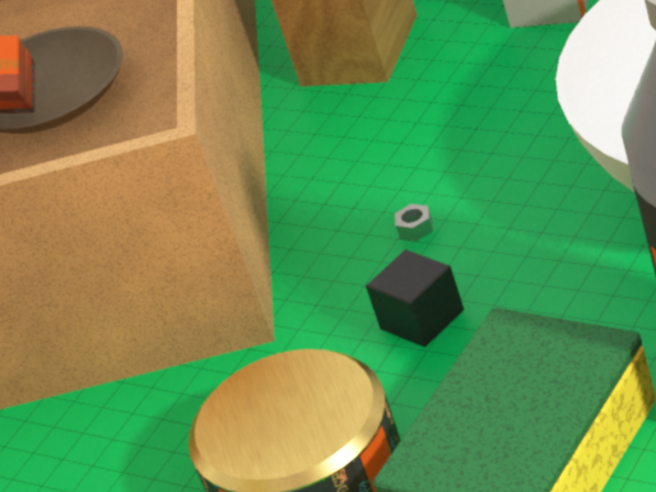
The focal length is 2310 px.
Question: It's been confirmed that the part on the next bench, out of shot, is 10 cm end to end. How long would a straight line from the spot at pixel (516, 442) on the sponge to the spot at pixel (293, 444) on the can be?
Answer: 9.6 cm

